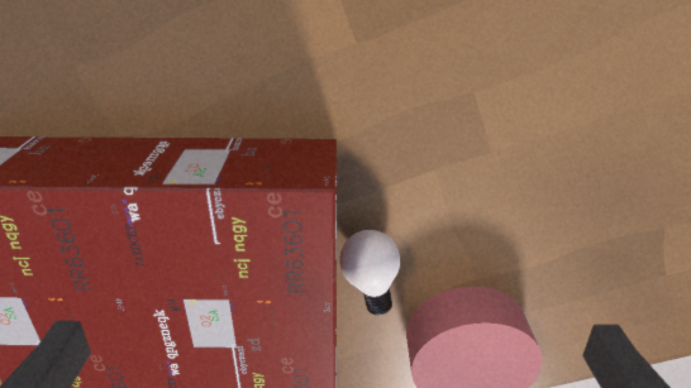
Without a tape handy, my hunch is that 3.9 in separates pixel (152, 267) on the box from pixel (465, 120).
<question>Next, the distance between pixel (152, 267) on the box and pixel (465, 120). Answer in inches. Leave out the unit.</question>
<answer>5</answer>
